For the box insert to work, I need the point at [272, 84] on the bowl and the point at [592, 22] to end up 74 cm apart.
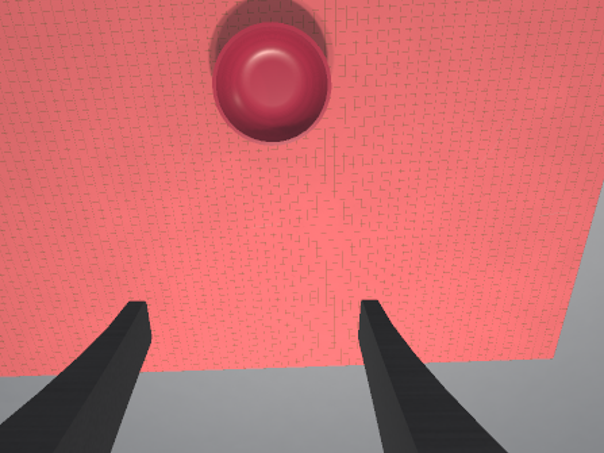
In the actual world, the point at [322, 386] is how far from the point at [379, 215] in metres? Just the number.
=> 1.083
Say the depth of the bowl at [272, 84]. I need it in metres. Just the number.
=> 0.339
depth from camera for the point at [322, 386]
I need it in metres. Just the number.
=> 1.352
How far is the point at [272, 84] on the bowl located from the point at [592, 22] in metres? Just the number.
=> 0.257
